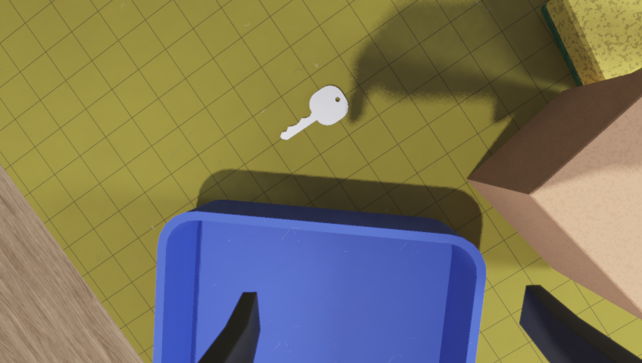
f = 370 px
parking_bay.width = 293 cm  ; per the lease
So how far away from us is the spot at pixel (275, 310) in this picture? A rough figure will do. 30 cm
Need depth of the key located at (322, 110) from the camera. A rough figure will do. 29 cm
